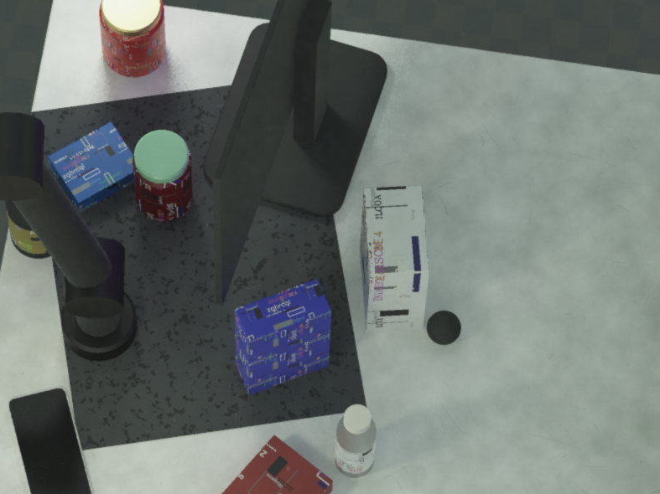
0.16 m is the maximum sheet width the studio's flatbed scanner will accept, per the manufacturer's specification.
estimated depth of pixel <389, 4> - 5.25 m
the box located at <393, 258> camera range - 4.23 m
